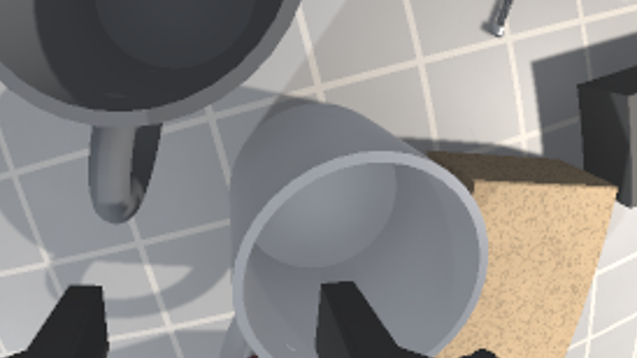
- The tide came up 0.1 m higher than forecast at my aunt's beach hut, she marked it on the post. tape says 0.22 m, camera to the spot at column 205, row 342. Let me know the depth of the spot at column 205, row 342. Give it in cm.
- The depth is 22 centimetres.
